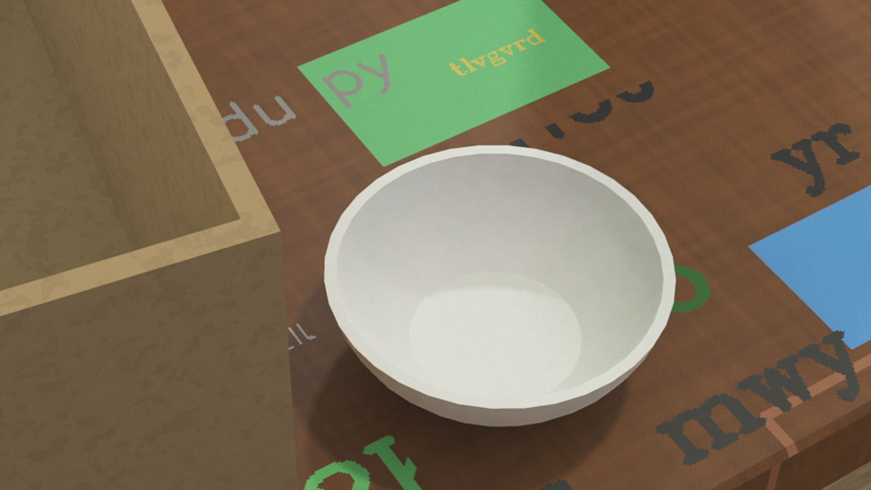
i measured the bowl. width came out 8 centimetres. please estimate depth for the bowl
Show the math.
True span = 8.0 cm (from the question)
Opposite edges: (325, 286), (674, 286)
Span in the image = 674 − 325 = 349 px
Focal length ≈ 1870 px
Distance from the camera = focal length × true span ÷ span in the image = 1870 × 8.0 ÷ 349 = 42.9 cm
